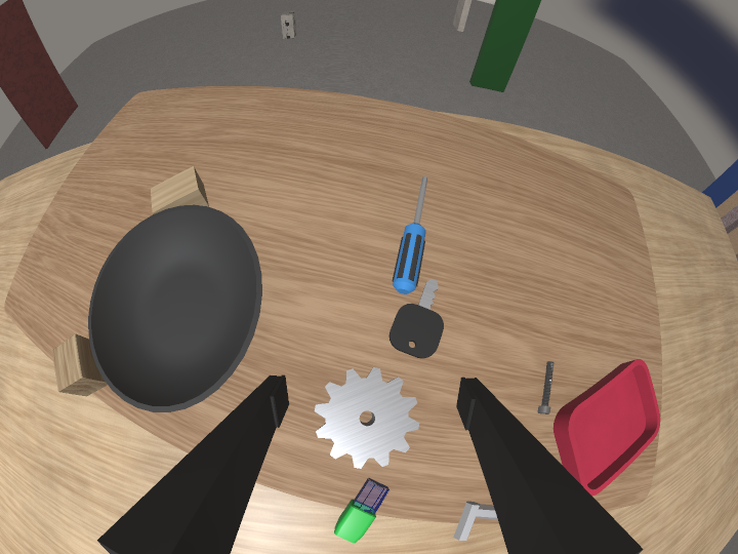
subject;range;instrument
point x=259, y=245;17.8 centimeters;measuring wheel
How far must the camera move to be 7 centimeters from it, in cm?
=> 10.8 centimeters
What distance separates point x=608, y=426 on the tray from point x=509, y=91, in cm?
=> around 211.5 centimeters
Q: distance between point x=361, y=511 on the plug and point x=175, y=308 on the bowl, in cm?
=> around 15 centimeters
